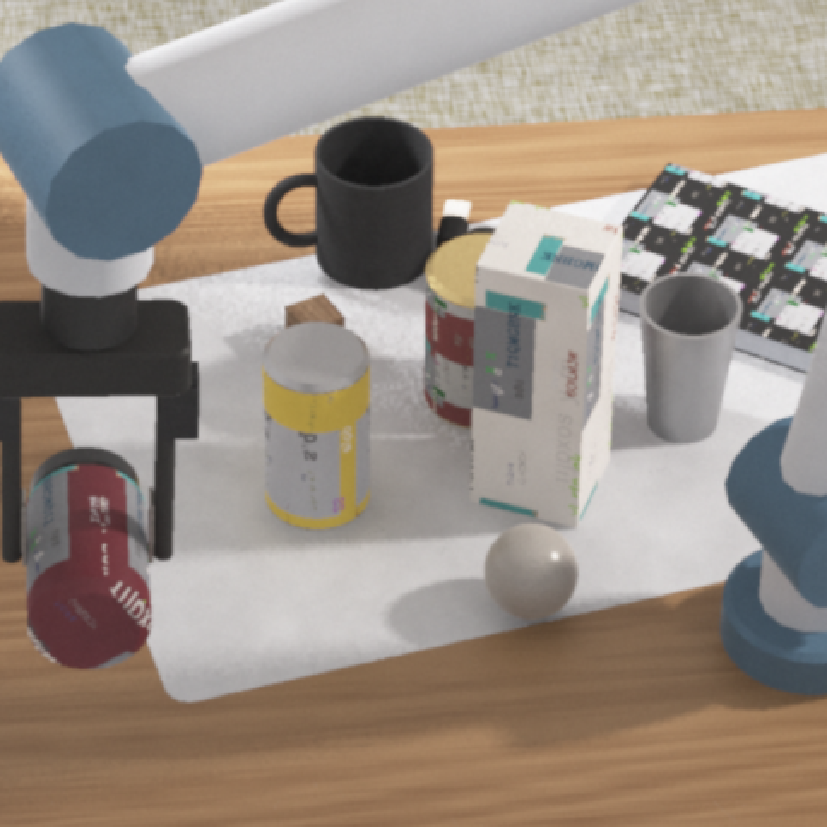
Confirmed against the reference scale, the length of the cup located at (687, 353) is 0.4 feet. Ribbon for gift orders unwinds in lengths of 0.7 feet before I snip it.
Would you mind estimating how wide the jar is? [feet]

0.2 feet

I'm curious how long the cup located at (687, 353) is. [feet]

0.4 feet

